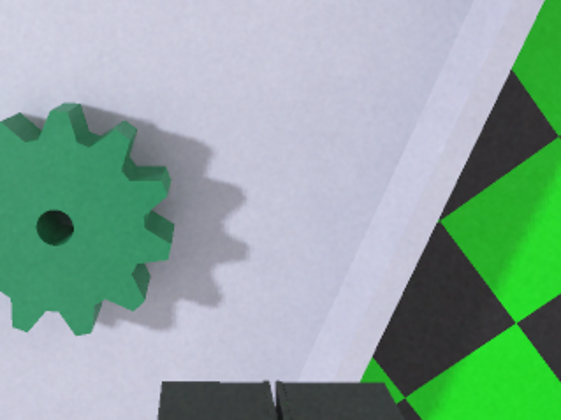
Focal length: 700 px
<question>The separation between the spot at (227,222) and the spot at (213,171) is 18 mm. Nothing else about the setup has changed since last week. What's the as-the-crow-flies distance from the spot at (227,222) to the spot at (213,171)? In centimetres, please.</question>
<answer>1.8</answer>
